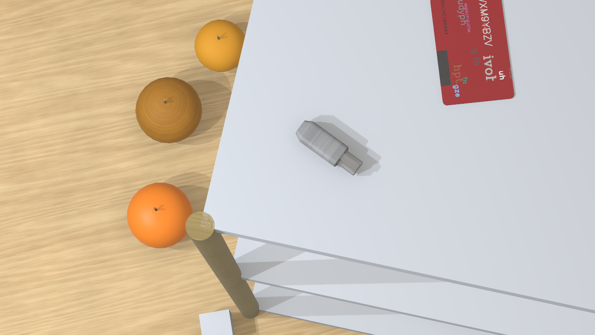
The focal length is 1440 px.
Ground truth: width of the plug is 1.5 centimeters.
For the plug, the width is 1.5 centimeters.
